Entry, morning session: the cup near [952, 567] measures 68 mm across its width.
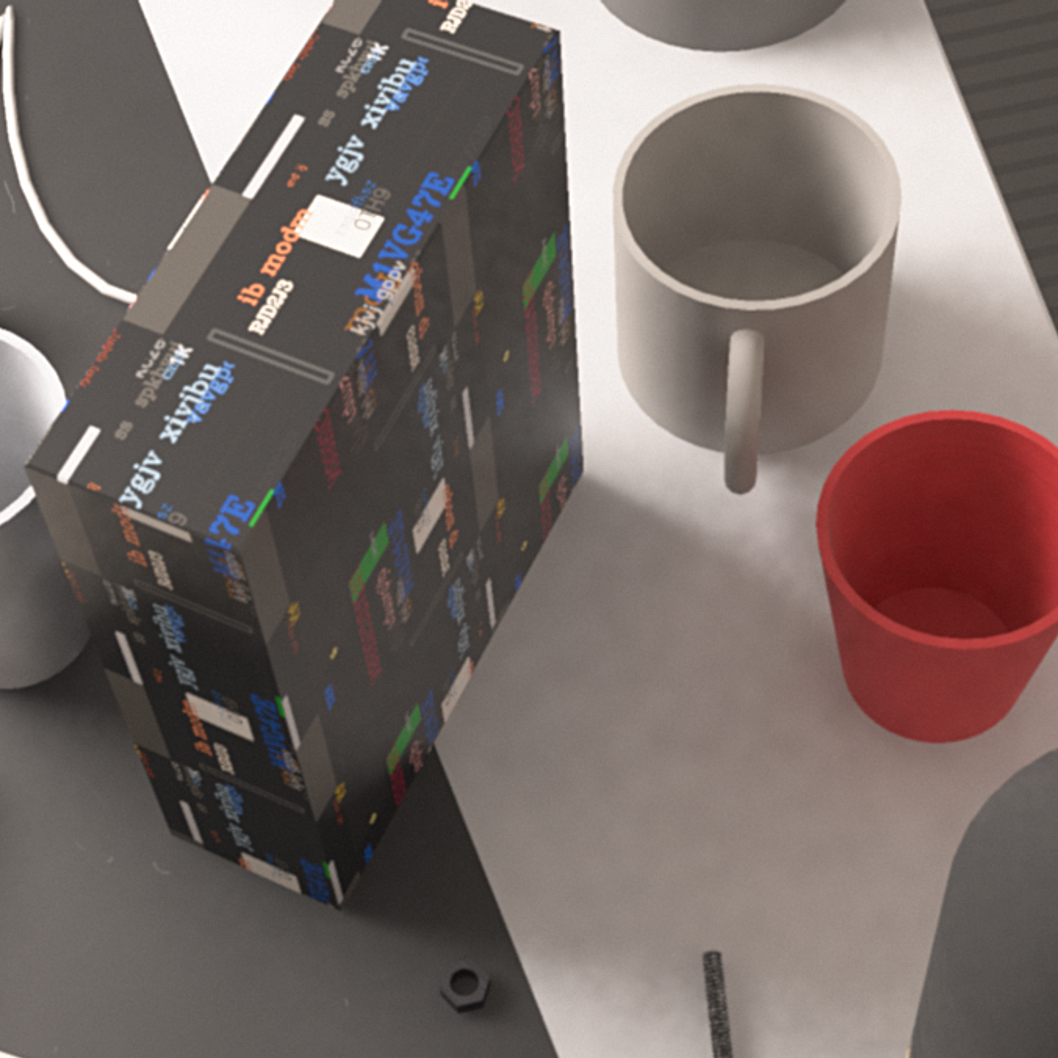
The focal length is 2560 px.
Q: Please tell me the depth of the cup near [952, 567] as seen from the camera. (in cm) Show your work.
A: Physical size: about 6.8 cm (given)
Endpoints: (822, 493), (1053, 639)
Size in the image = sqrt((1053 - 822)^2 + (639 - 493)^2) = 273 px
Distance = focal length * physical size / size in the image = 2560 * 6.8 / 273 = 63.8 cm
